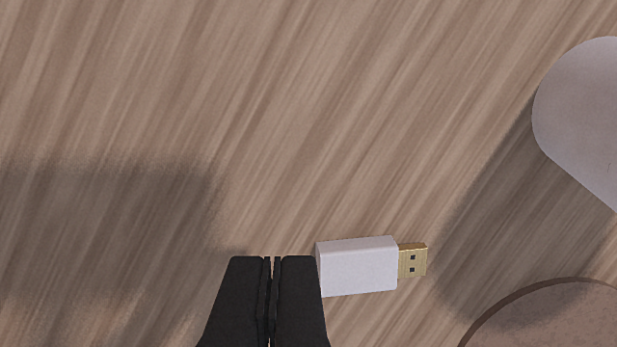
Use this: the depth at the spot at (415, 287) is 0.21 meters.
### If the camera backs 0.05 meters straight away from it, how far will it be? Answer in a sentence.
That would be 0.26 meters.

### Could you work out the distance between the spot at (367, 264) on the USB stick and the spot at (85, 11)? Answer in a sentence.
It comes to 0.124 meters.

